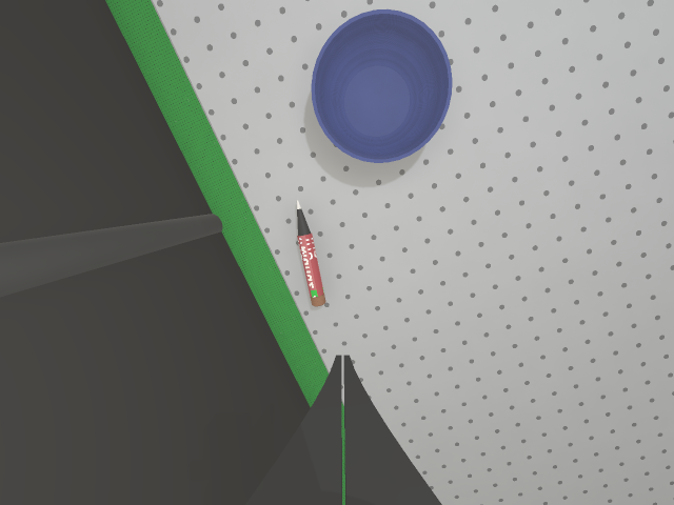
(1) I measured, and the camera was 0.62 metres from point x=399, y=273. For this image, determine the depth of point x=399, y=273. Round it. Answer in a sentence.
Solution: The camera is 0.62 metres from point x=399, y=273.
